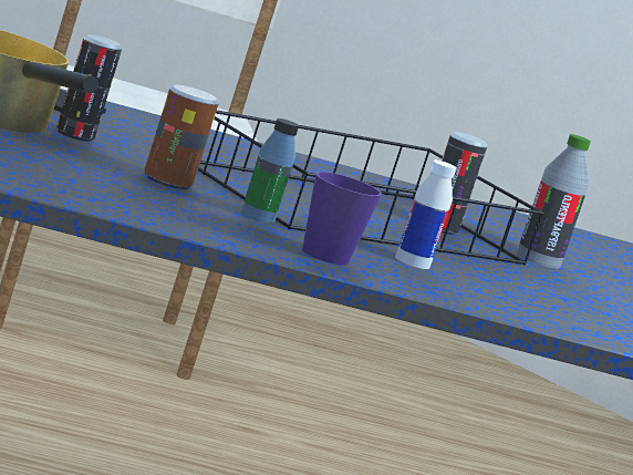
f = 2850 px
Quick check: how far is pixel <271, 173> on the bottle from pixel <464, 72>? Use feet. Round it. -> 10 feet.
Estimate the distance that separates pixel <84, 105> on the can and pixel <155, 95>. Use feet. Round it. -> 7 feet.
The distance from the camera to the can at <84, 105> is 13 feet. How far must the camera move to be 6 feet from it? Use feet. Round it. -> 7 feet.
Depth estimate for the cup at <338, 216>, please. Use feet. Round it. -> 12 feet.
